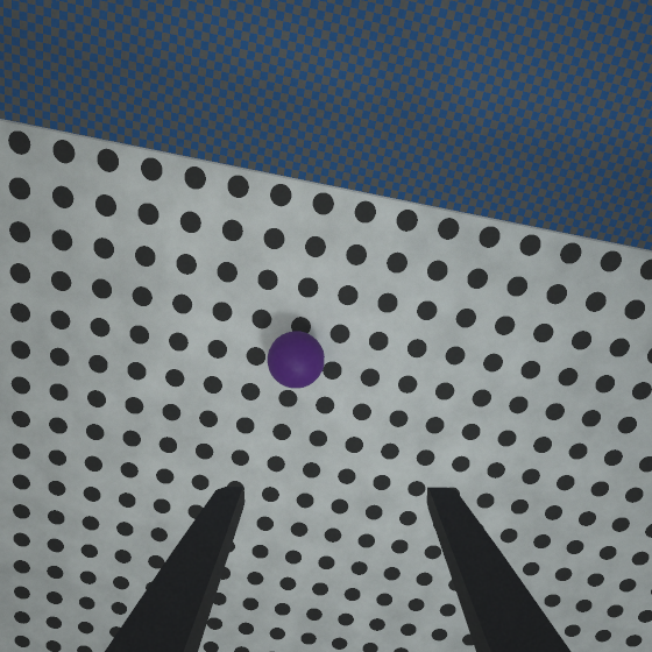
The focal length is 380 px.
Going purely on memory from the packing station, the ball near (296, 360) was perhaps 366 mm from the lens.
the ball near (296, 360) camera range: 345 mm
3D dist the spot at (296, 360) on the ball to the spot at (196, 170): 205 mm
